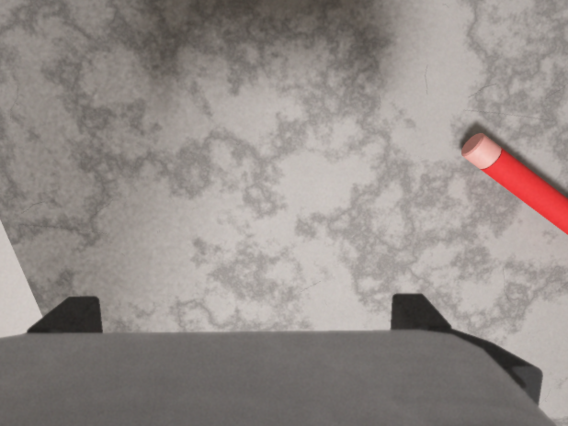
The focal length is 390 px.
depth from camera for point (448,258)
Roughly 24.6 centimetres
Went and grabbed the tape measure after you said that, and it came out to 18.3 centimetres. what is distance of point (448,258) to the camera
18.3 centimetres
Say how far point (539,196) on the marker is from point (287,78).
Roughly 11.6 centimetres
